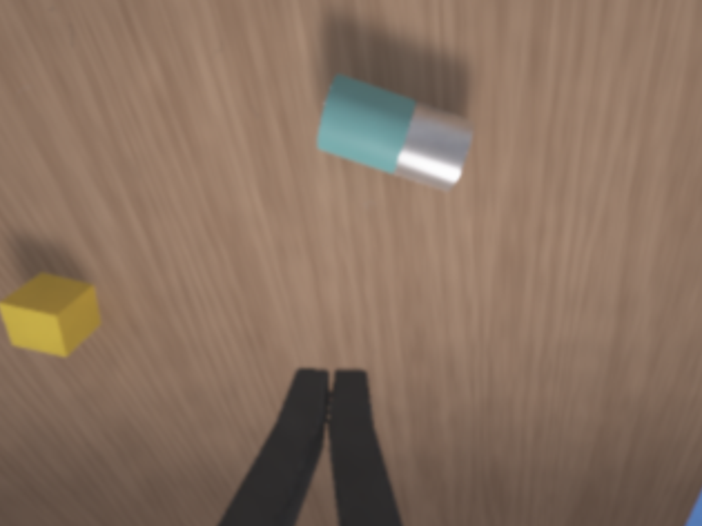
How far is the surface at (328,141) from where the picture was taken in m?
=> 0.147
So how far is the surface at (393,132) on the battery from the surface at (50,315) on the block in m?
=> 0.18
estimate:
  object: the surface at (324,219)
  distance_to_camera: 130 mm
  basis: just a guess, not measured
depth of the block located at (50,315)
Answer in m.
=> 0.207
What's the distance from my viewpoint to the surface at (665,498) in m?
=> 0.251
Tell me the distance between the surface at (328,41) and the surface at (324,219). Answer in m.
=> 0.069
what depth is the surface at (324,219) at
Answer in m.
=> 0.19
